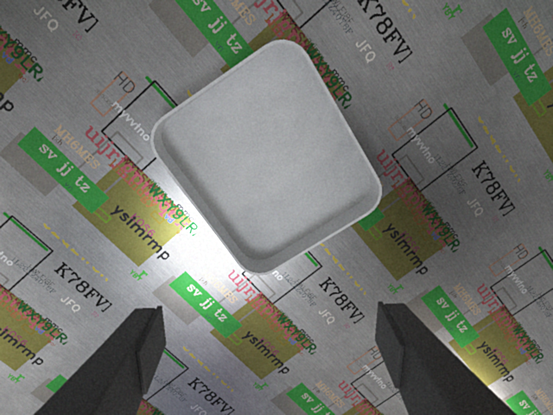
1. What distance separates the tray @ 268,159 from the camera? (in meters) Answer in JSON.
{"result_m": 0.324}
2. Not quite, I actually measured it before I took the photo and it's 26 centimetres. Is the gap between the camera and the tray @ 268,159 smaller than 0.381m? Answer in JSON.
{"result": true}
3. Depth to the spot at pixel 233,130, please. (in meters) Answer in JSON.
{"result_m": 0.253}
